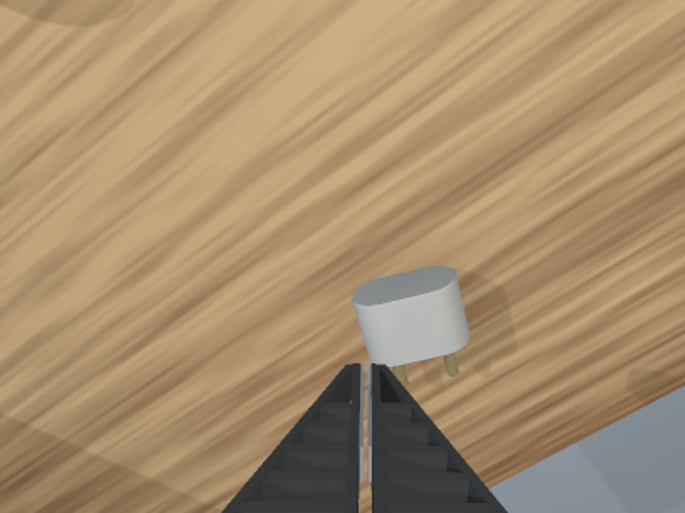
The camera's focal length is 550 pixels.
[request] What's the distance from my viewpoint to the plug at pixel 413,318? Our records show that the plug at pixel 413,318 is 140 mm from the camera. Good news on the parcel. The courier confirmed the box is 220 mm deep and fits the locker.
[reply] 140 mm
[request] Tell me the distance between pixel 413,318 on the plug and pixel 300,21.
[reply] 78 mm
